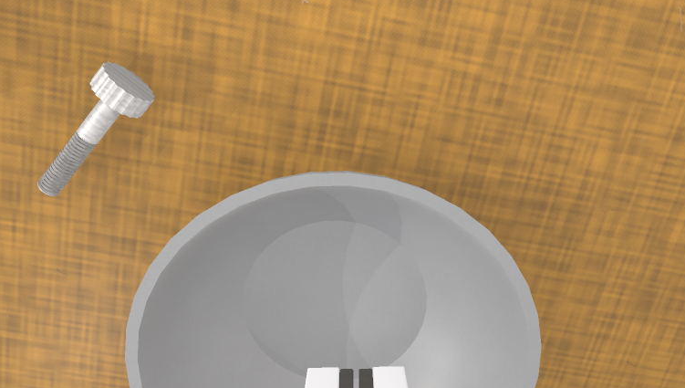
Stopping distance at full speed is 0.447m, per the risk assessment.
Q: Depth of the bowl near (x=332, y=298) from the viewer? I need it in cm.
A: 18.7 centimeters
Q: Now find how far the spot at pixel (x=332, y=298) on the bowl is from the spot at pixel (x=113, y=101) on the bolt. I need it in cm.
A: 8 centimeters
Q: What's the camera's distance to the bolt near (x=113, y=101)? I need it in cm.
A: 15.5 centimeters
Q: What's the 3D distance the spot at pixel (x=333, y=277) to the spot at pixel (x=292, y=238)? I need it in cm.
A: 1.6 centimeters
